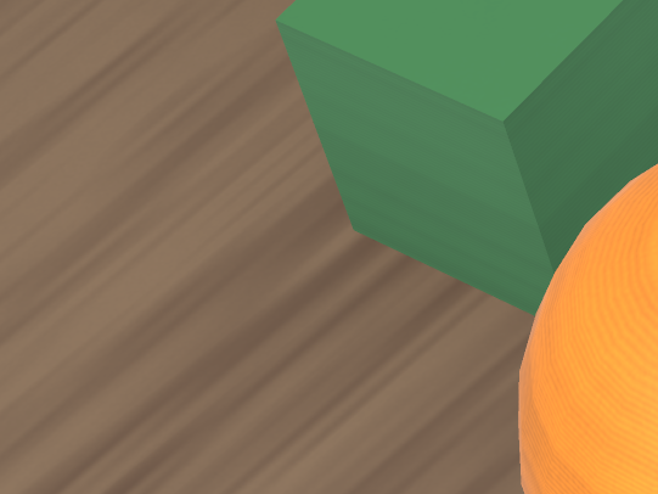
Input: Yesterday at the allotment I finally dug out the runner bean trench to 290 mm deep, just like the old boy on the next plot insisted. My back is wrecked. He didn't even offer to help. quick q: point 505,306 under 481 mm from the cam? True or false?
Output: False
